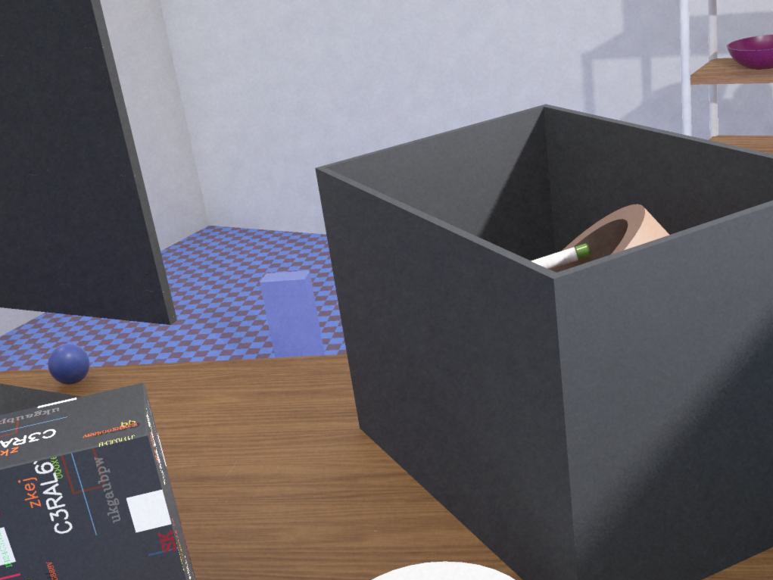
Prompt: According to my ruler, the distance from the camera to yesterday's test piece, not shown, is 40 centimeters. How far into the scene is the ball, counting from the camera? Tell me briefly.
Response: I'd estimate 101 centimeters.

